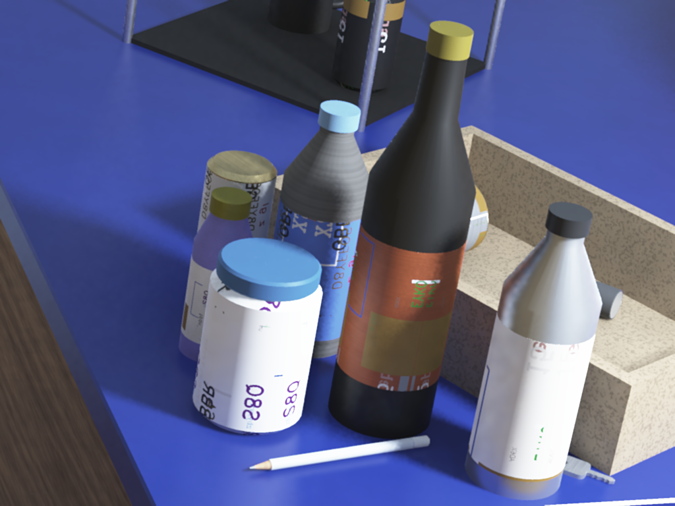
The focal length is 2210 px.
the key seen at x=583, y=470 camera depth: 5.2ft
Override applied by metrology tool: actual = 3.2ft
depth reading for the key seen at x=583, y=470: 3.2ft
